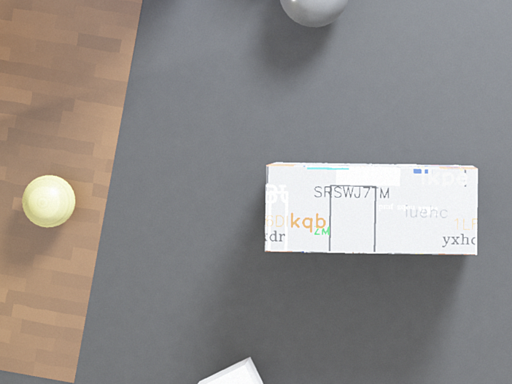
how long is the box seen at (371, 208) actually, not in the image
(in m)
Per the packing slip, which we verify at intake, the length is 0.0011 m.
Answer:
0.0011 m can't be right. It looks like about 0.16 m.
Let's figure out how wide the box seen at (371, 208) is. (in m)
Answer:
0.07 m
